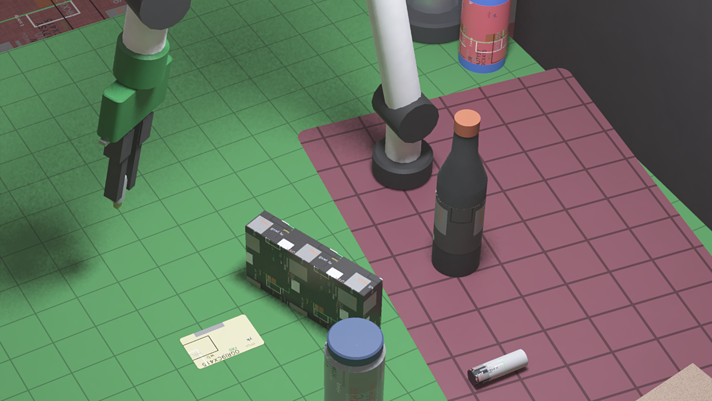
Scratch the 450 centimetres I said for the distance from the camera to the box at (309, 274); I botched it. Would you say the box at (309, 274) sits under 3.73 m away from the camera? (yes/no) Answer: Yes.
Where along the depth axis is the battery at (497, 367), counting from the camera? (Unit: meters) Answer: That's 2.04 m.
